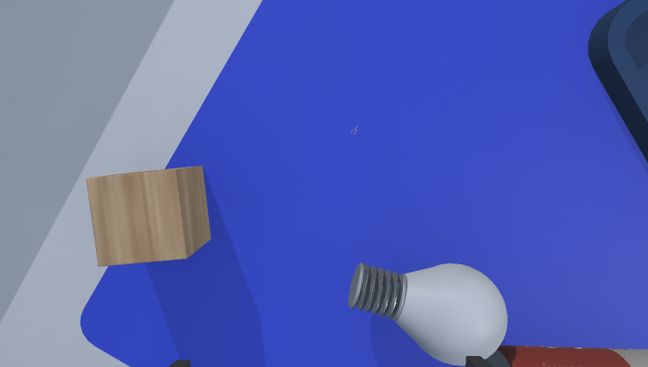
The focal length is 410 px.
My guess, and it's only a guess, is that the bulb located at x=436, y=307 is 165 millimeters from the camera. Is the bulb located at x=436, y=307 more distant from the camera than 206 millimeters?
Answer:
No
